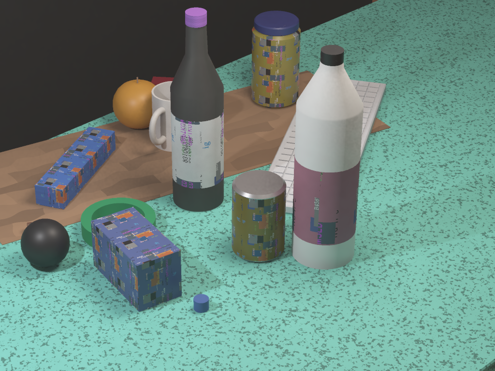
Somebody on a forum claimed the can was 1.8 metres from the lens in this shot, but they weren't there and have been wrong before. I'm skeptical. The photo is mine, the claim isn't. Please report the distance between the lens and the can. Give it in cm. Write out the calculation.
True size ~ 12.7 cm
Edges: (259, 170), (259, 262)
Size in the image = 262 - 170 = 92 px
Focal length ~ 1260 px
Depth = focal length * true size / size in the image = 1260 * 12.7 / 92 = 173.9 cm
